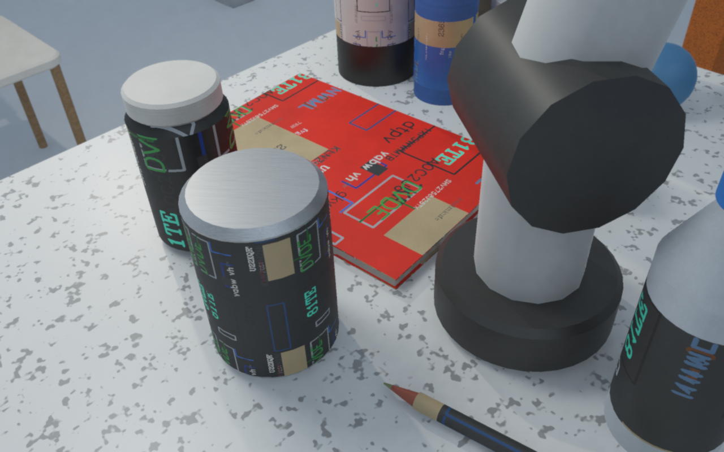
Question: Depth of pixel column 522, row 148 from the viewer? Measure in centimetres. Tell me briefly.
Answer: 28.2 cm, roughly.

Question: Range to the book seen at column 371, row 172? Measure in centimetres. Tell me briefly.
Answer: Maybe 51.2 cm.

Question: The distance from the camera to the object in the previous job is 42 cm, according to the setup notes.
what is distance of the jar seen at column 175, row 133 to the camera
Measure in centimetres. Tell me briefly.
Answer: It's about 39.8 cm away.

